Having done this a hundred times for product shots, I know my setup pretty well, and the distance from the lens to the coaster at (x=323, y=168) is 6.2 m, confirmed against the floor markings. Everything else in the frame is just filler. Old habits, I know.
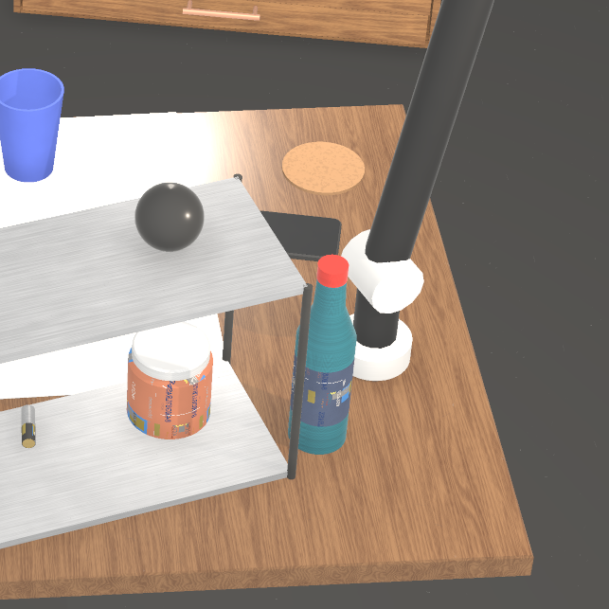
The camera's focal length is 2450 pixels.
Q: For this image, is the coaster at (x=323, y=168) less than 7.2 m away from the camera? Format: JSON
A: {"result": true}
